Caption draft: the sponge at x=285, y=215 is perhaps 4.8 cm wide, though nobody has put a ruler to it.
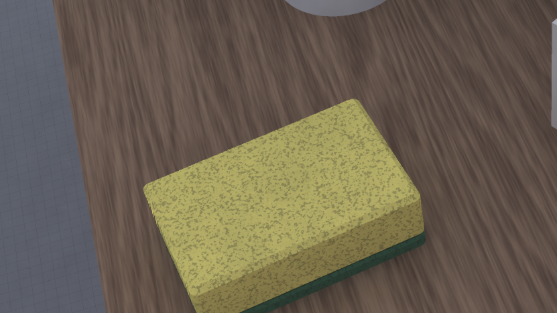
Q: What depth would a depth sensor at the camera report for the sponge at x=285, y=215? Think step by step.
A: True span ≈ 6.1 cm
Edges: (257, 138), (322, 288)
Apparent span = sqrt((322 - 257)^2 + (288 - 138)^2) = 163 px
Focal length ≈ 1240 px
Depth = focal length * true span / apparent span = 1240 * 6.1 / 163 = 46.4 cm
